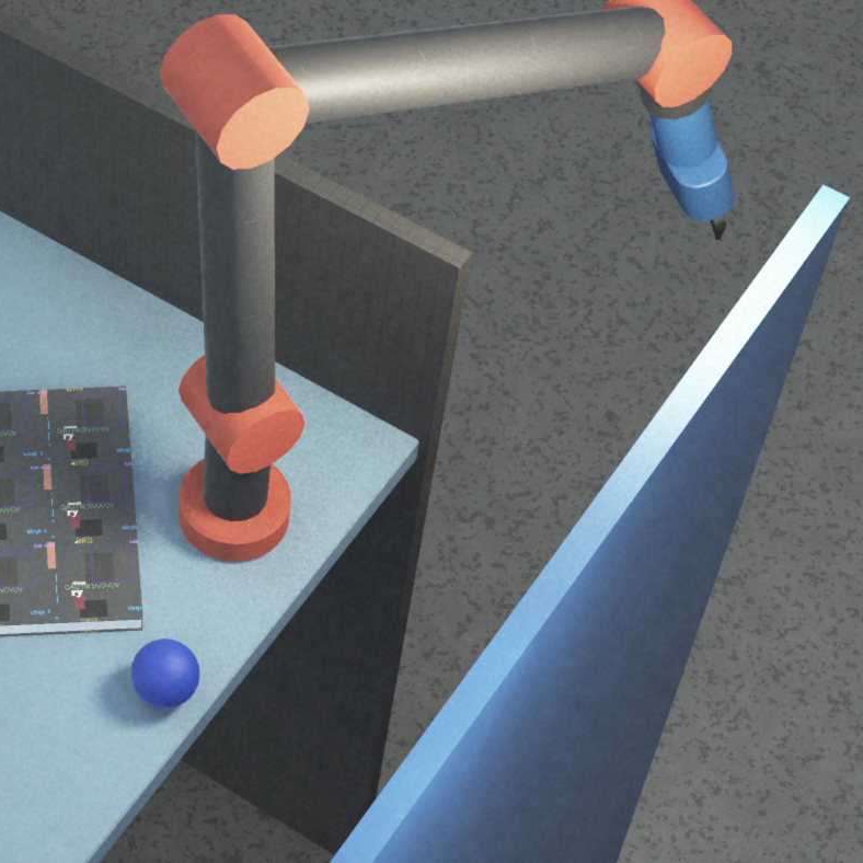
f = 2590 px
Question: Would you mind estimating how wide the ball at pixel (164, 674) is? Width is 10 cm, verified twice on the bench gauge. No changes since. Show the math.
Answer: Actual size = 10.0 cm (as stated)
Answer: 10.0 cm
